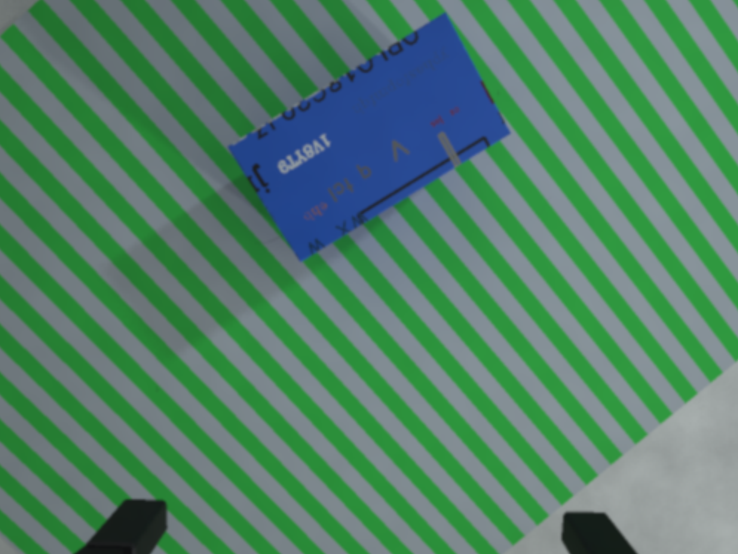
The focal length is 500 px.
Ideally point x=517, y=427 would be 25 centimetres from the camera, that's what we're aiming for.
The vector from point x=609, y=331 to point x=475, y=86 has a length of 19 centimetres.
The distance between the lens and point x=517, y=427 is 32 centimetres.
